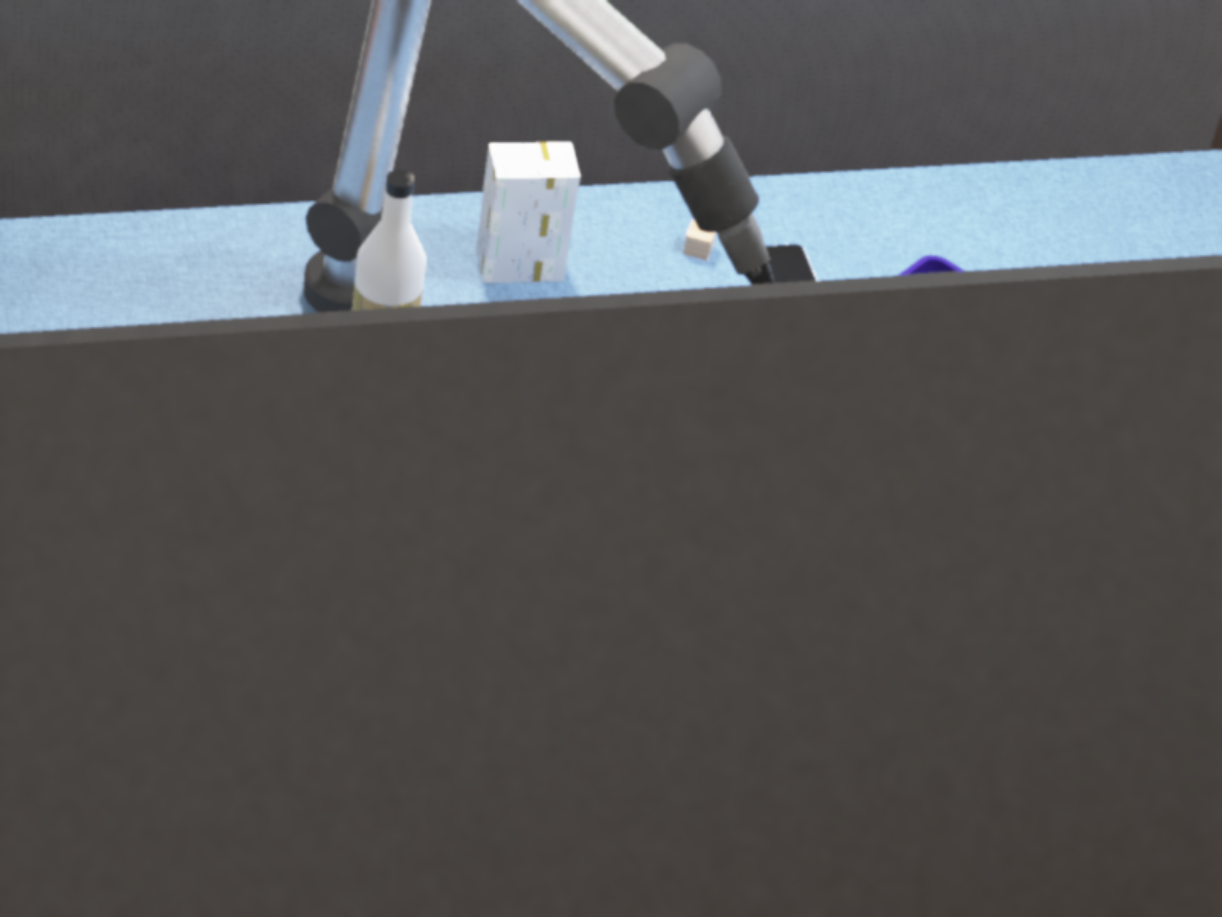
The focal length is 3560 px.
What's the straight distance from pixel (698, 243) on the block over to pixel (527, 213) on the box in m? 0.24m.
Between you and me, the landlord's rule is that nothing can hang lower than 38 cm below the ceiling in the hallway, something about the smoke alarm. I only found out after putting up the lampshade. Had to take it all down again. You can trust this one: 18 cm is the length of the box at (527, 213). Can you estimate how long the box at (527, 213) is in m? 0.18m.
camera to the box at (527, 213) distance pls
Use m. 4.31m.
